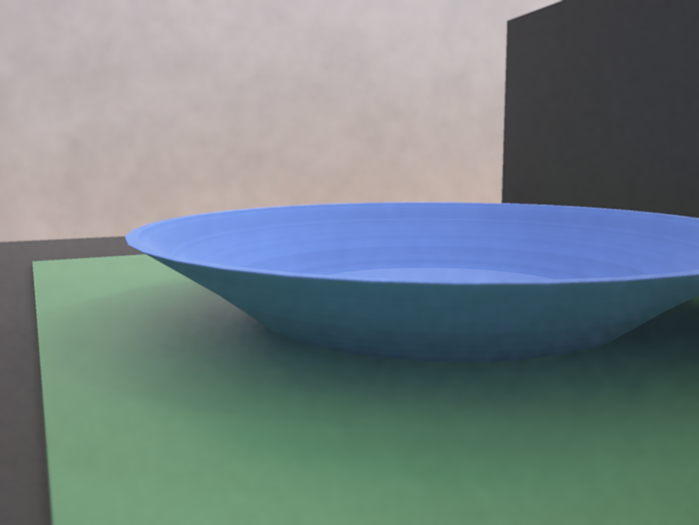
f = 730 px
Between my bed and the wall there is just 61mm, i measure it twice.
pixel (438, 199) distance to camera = 708mm
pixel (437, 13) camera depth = 678mm
